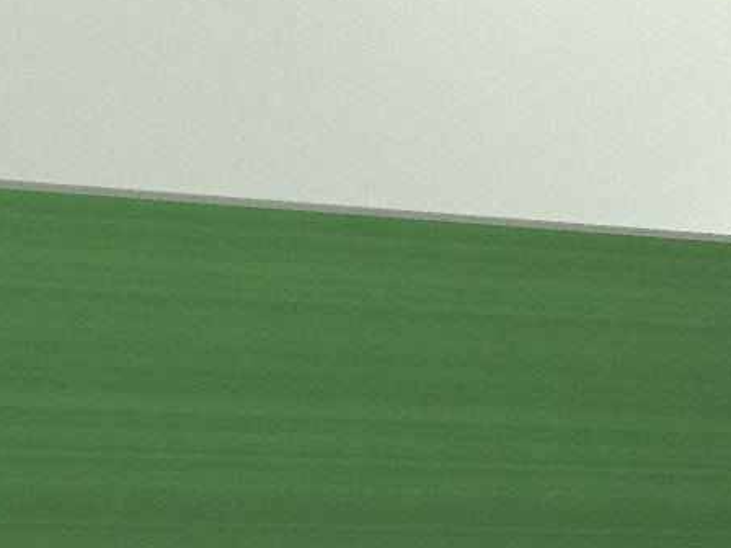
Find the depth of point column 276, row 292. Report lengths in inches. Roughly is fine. 8 inches
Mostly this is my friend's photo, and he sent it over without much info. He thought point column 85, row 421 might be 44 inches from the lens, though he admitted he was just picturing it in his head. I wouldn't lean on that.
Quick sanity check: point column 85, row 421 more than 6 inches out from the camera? yes
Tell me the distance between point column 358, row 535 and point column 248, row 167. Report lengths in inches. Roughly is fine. 2 inches
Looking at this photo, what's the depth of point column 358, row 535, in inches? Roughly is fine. 9 inches
